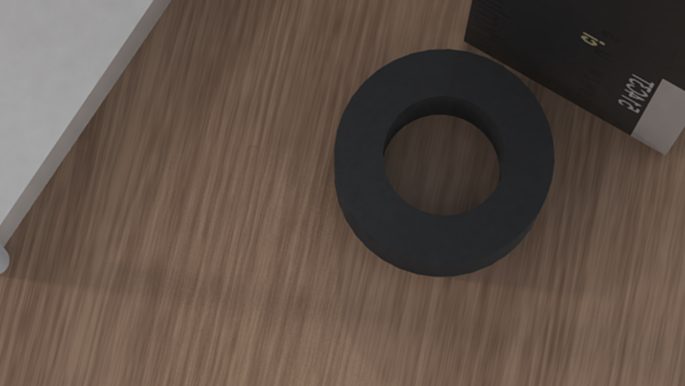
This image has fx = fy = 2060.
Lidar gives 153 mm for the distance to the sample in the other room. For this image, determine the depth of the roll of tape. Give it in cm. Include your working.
True size ≈ 5.7 cm
Edges: (338, 128), (546, 197)
Apparent size = √((546 − 338)² + (197 − 128)²) = 219 px
Distance = focal length × true size / apparent size = 2060 × 5.7 / 219 = 53.6 cm
